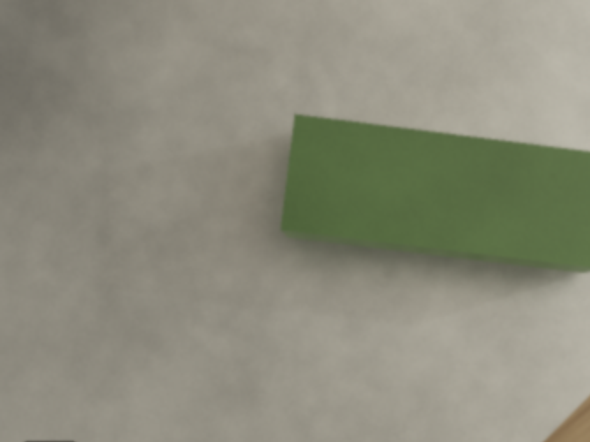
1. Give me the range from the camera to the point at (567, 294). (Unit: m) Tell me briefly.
Estimated at 0.33 m.
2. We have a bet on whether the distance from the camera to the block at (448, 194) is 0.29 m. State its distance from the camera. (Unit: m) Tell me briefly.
Its depth is about 0.31 m.
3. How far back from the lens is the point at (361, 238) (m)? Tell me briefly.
I'd estimate 0.31 m.
